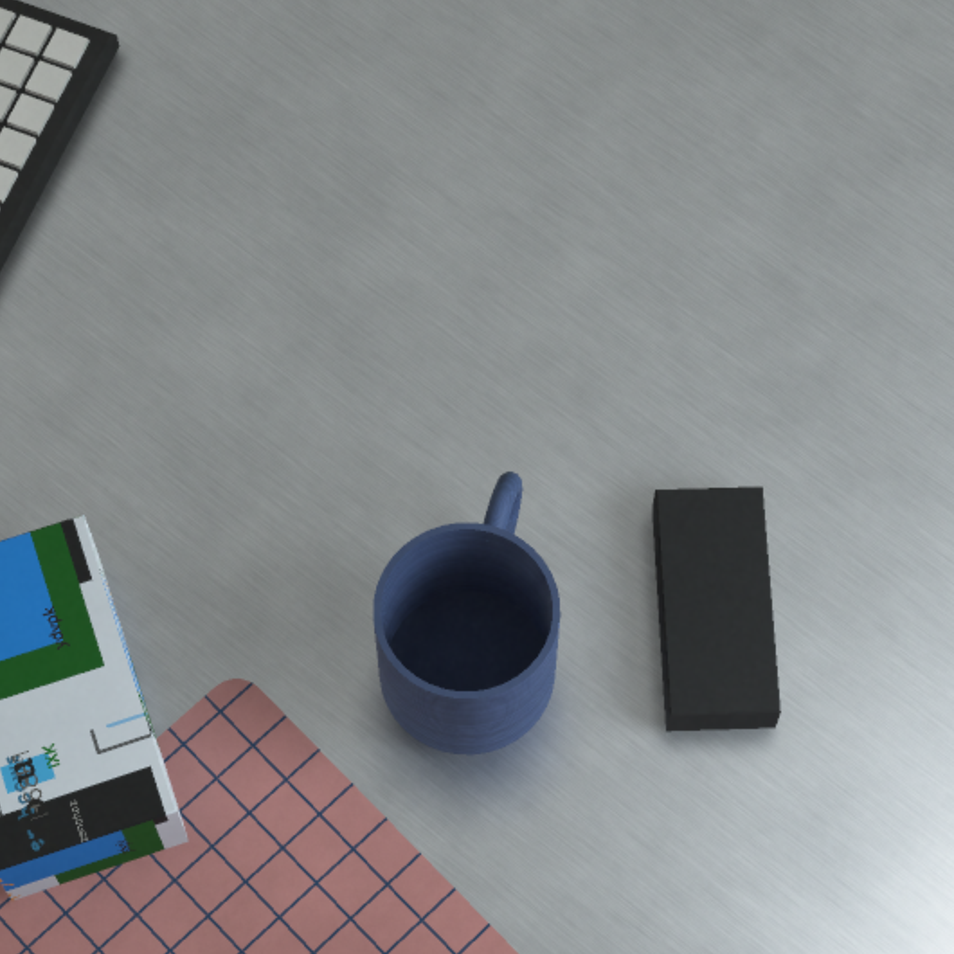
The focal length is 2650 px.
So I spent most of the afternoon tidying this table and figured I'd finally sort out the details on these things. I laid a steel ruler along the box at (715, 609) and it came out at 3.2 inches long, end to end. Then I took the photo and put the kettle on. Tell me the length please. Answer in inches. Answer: 3.2 inches
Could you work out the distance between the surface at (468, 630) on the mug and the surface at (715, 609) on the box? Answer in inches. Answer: 3.2 inches
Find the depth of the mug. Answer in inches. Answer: 34.7 inches
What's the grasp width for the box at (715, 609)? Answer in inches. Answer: 1.4 inches
